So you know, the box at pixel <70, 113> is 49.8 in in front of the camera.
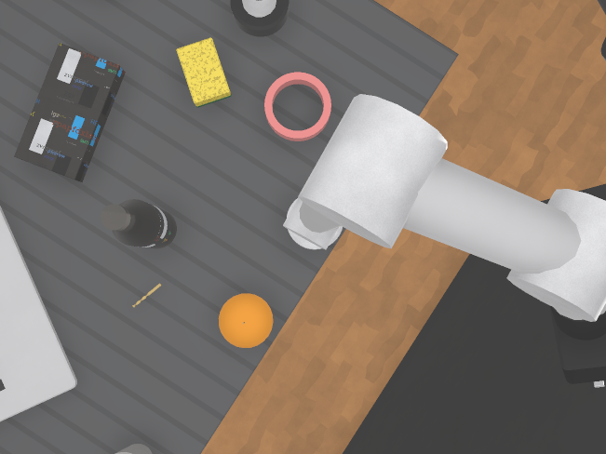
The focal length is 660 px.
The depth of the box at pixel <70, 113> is 49.8 in.
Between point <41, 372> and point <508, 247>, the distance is 40.4 in.
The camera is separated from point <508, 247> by 21.2 in.
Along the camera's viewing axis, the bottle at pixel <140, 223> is 42.2 in out.
